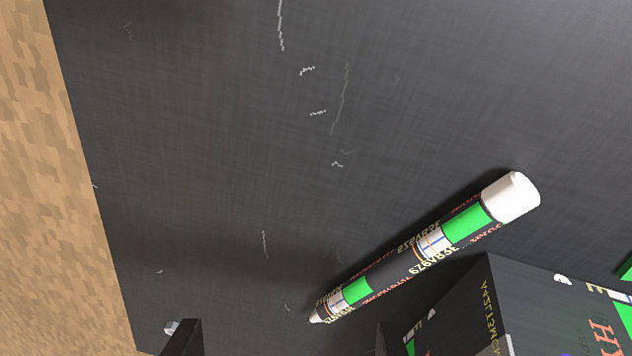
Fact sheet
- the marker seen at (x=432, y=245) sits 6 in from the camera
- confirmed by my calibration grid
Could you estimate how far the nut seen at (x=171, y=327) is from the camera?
11 in

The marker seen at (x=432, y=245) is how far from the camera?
6 in

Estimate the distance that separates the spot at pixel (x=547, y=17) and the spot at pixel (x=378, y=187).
3 in

